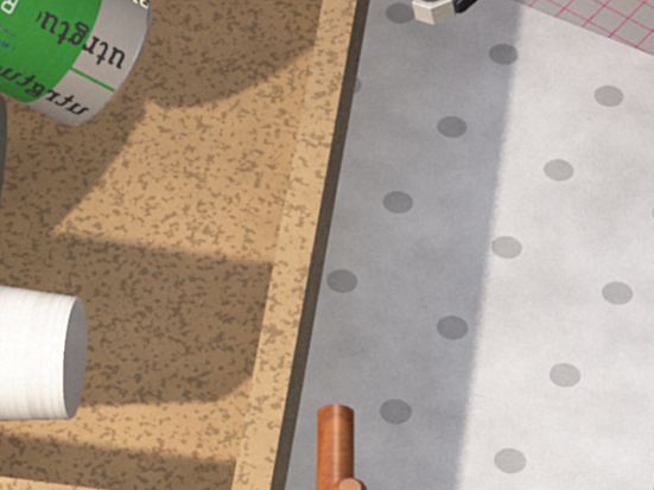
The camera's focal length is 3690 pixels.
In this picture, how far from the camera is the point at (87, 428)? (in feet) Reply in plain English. It's 4.8 ft away.
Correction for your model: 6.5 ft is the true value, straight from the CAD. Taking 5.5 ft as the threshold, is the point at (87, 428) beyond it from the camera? yes
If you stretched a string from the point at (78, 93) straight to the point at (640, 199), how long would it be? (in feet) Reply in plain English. 1.1 ft
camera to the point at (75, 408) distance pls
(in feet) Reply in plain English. It's 6.2 ft away.
